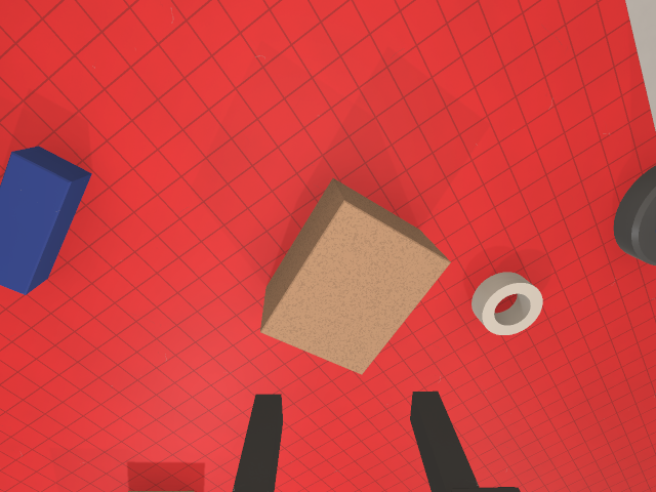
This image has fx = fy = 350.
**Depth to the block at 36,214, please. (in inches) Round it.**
approx. 9 inches

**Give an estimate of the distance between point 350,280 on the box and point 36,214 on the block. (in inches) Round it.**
approx. 8 inches

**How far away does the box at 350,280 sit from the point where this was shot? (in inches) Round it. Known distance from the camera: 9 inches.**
9 inches

